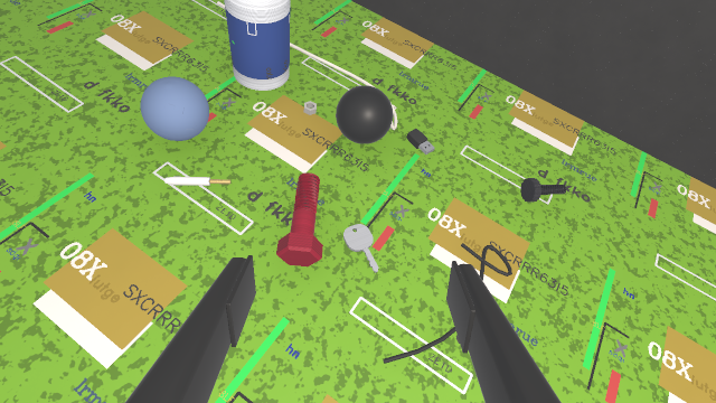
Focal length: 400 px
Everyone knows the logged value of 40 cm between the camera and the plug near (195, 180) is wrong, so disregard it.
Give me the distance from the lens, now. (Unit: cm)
34.7 cm
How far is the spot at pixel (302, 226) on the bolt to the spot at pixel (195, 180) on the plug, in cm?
10.9 cm
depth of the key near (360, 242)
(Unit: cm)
34.3 cm
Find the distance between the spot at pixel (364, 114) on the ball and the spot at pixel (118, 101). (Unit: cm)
24.5 cm
